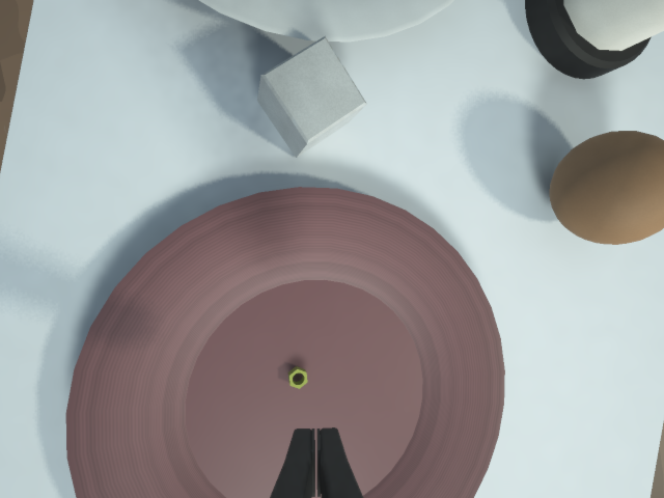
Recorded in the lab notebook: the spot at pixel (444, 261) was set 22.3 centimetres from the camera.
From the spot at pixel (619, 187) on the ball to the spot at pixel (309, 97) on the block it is 16.7 centimetres.
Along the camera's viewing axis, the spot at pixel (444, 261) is 22.3 centimetres out.
